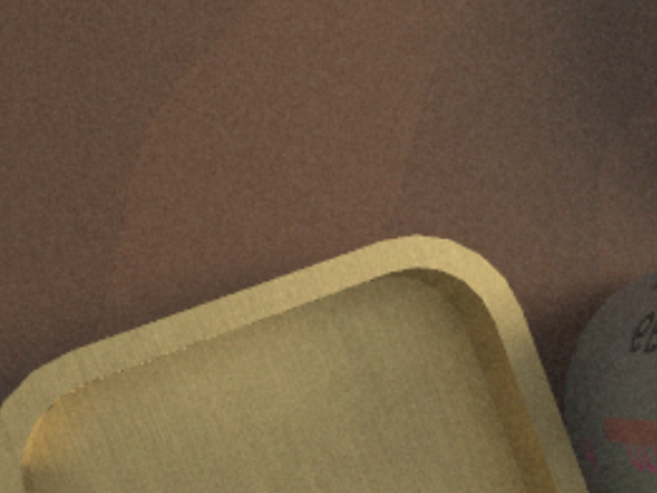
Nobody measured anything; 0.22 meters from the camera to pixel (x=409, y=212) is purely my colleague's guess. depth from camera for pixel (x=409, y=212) around 0.255 meters
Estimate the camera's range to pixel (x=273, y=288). around 0.223 meters
